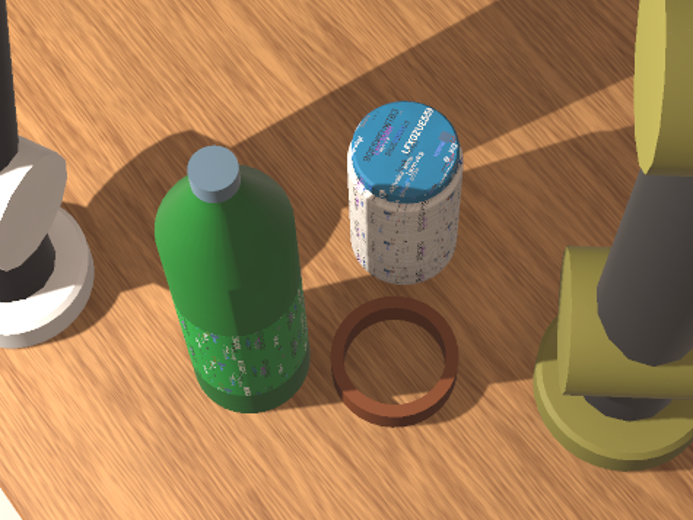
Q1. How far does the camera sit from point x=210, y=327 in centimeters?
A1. 107.2 cm.

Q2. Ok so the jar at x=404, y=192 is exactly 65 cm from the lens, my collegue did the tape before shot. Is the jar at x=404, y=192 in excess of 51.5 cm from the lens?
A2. Yes.

